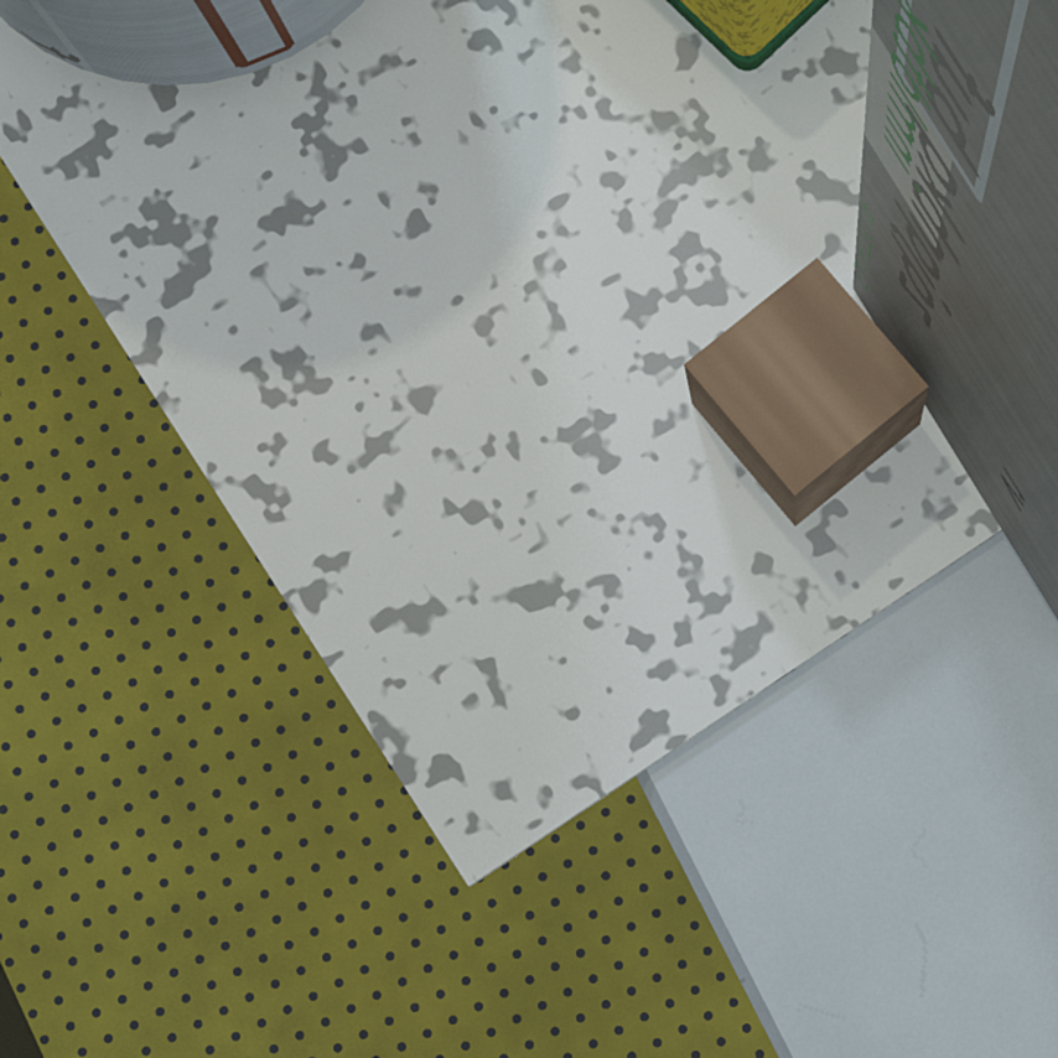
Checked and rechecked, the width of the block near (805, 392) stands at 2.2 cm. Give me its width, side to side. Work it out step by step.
True size ≈ 2.2 cm (as stated)
So the width is 2.2 cm.
